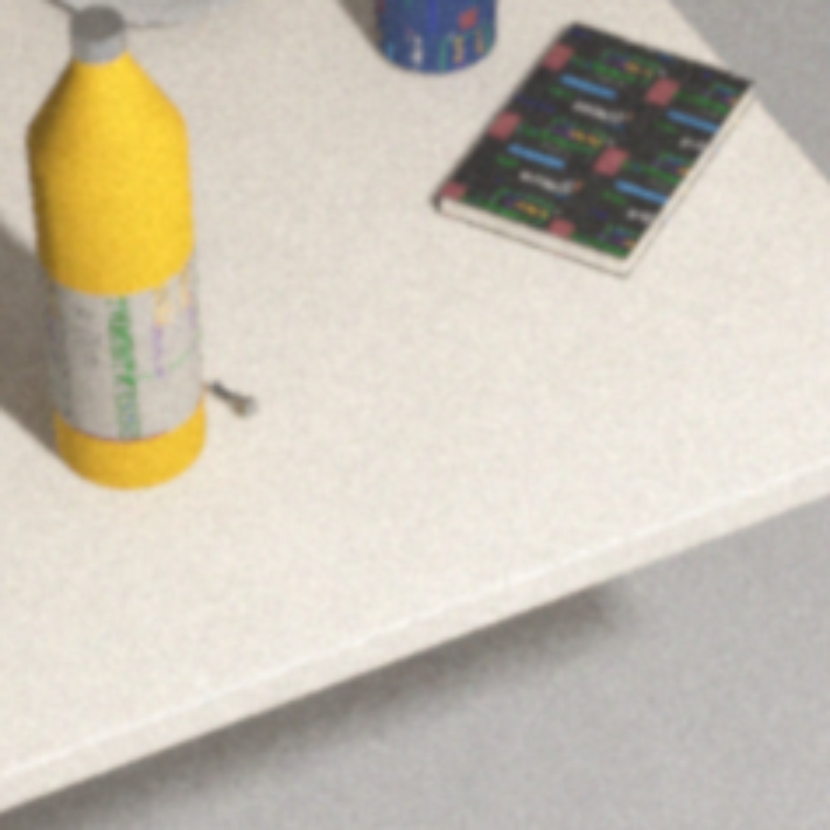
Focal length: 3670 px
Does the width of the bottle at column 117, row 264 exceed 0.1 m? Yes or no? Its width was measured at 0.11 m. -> yes
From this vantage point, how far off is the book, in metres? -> 2.91 m
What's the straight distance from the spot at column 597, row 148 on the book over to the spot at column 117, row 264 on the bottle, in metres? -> 0.54 m
